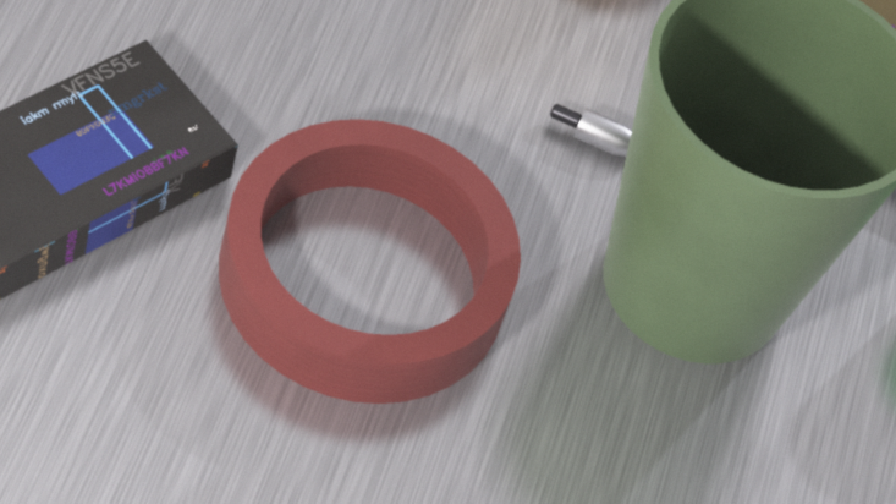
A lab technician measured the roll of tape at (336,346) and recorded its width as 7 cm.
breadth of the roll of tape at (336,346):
7 cm.
